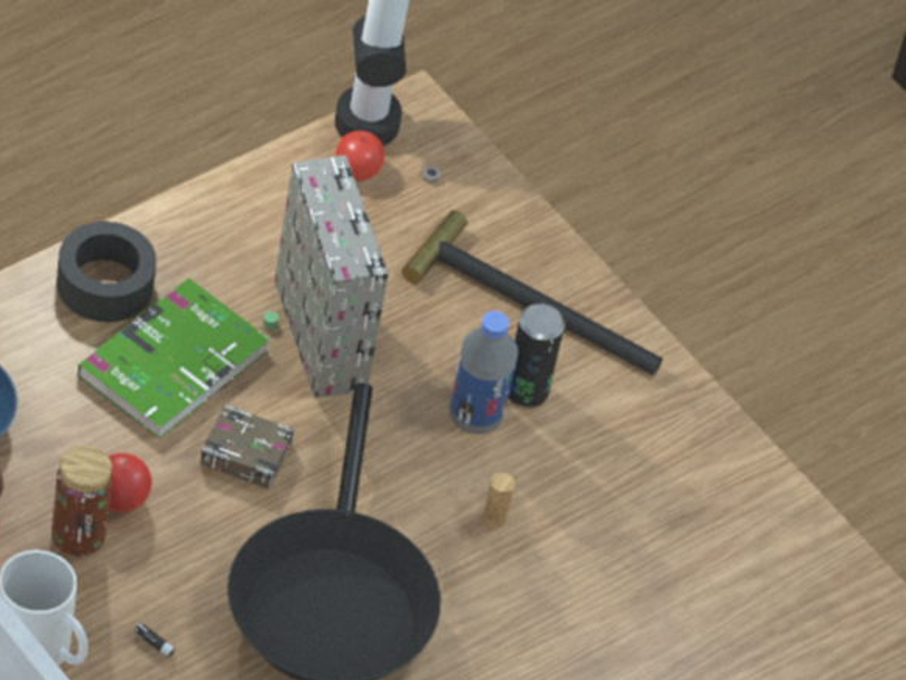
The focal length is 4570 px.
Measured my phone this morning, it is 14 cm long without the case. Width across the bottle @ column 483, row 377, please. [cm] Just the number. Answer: 6
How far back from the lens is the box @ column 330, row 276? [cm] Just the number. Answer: 516
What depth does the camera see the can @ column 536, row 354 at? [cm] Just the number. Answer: 526
